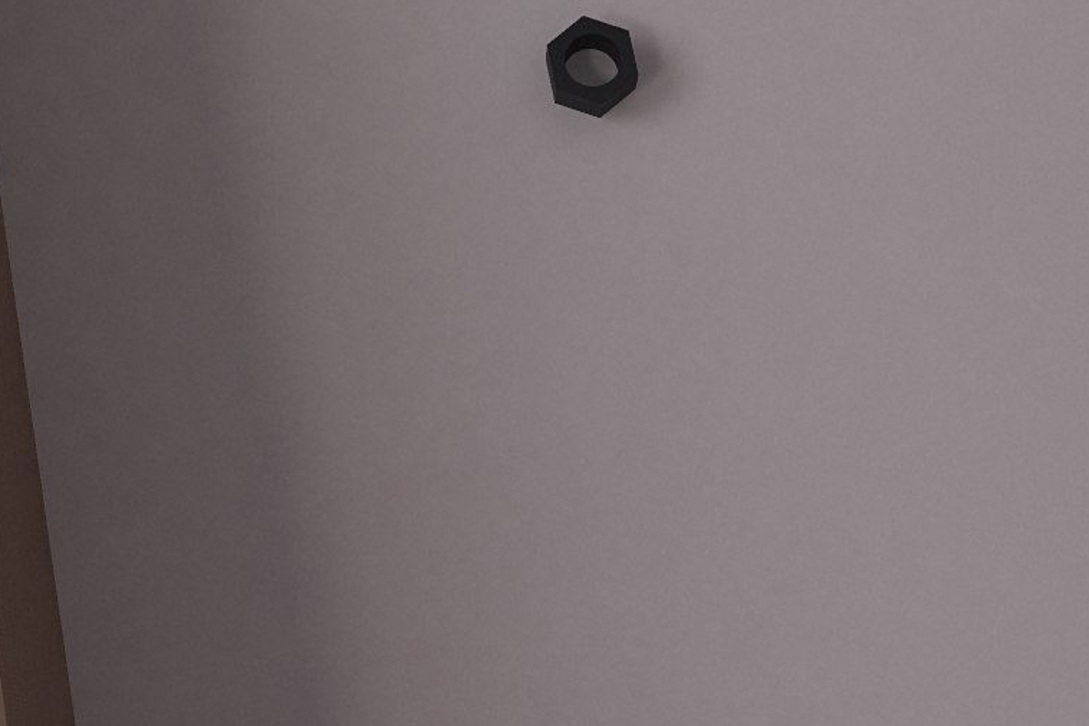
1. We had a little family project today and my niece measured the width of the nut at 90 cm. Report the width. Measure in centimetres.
It looks closer to 1 cm, so I'd double-check that 90 cm.
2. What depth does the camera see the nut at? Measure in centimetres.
About 27.8 cm
